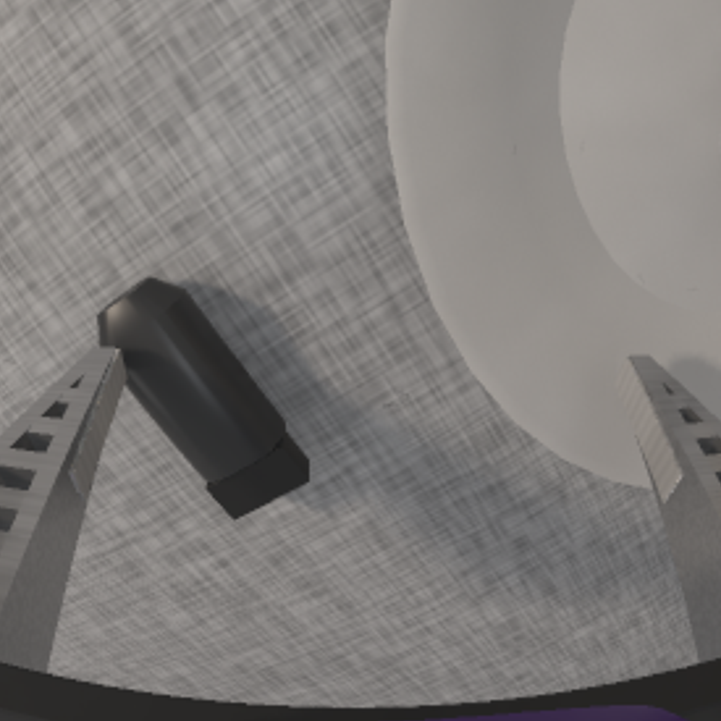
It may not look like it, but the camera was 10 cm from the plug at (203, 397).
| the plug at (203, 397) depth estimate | 10 cm |
